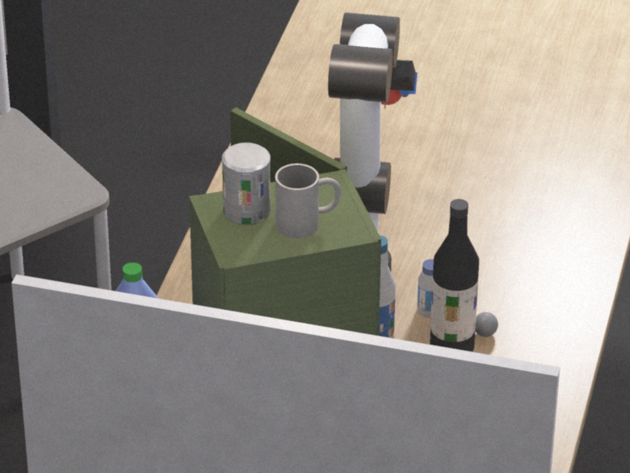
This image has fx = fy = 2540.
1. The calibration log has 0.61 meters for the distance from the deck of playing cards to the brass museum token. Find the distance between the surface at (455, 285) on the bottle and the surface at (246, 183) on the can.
0.47 meters
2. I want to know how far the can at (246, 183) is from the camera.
3.89 meters
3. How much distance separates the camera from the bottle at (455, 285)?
4.18 meters
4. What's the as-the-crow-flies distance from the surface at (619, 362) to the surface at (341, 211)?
1.71 meters
